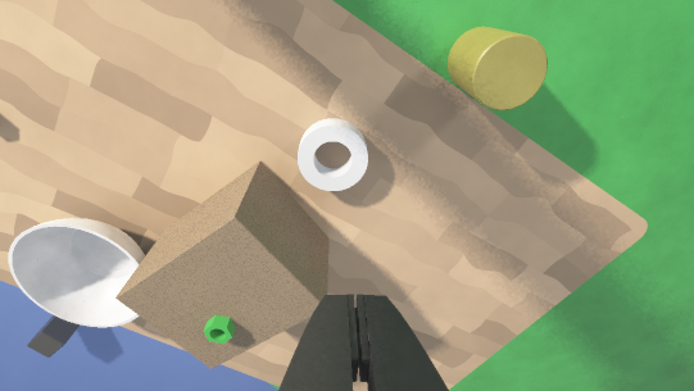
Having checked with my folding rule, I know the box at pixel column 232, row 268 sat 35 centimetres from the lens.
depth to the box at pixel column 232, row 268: 35 centimetres
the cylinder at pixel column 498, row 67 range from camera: 31 centimetres
